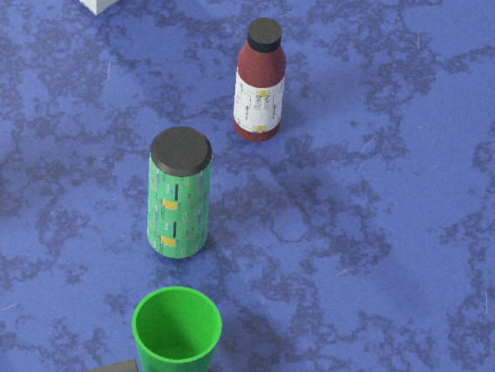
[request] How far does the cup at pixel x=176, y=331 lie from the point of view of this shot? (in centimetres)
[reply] The camera is separated from the cup at pixel x=176, y=331 by 201 cm.
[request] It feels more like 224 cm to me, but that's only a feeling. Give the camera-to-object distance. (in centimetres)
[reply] The distance from the camera to the cup at pixel x=176, y=331 is 201 cm.
